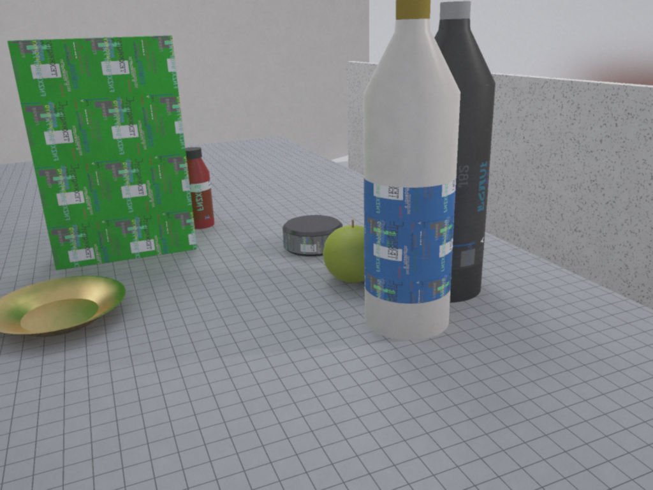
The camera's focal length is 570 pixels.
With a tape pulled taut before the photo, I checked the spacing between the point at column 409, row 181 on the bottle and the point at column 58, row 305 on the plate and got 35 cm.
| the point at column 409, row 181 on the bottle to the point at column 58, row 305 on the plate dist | 35 cm. |
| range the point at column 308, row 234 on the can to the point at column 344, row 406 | 27.7 cm. |
